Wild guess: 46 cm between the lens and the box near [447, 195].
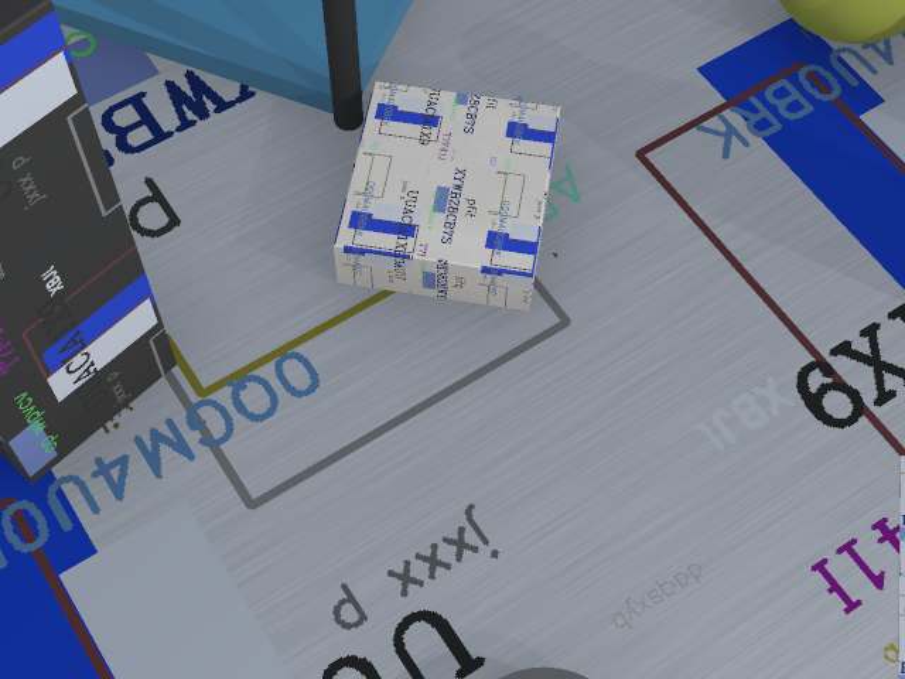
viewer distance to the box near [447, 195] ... 54.4 cm
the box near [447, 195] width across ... 7.8 cm
